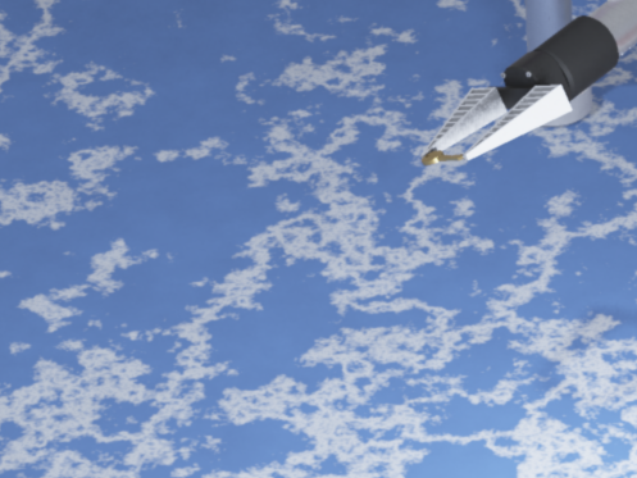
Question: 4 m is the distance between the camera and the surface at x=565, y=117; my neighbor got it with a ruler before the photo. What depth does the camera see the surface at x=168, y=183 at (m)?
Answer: Approximately 3.97 m

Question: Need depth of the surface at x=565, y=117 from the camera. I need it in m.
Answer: 4 m

